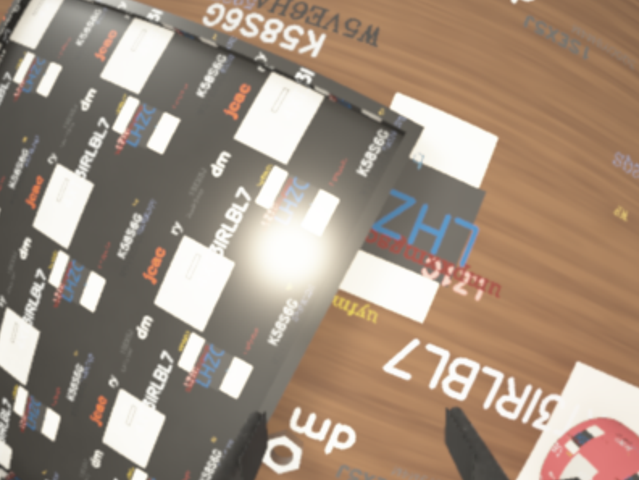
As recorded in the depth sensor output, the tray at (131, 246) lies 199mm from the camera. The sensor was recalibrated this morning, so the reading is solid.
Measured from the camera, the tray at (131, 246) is 199mm away.
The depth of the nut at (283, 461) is 191mm.
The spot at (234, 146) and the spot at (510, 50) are 133mm apart.
